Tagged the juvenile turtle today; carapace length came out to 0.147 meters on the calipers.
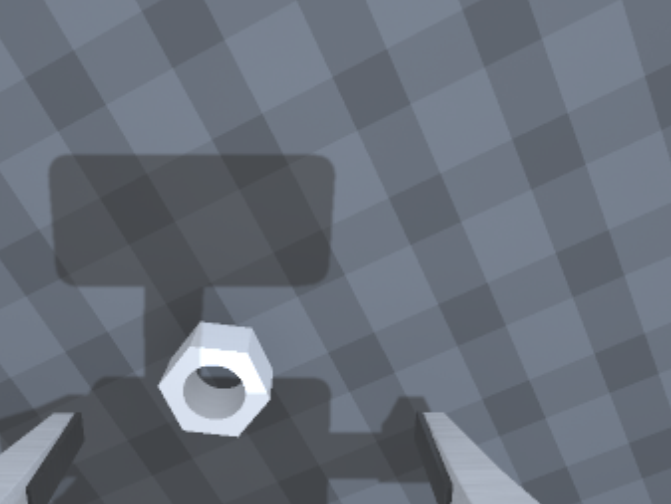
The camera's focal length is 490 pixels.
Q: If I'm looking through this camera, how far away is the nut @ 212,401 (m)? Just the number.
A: 0.138
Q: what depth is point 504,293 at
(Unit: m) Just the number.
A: 0.139
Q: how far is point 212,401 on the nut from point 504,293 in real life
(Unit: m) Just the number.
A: 0.087
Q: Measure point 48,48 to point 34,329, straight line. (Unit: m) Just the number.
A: 0.077
